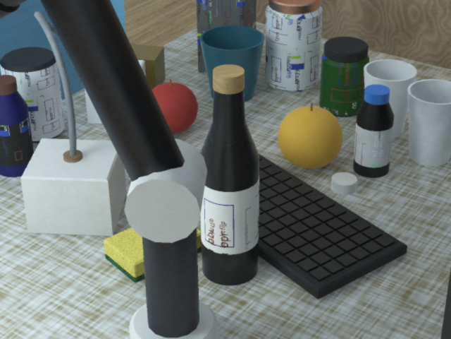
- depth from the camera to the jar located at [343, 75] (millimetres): 1252
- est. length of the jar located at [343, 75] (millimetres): 110
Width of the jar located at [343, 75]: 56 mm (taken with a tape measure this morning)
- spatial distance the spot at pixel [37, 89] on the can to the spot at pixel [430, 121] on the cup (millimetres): 467
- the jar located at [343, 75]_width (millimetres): 56
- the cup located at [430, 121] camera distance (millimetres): 1063
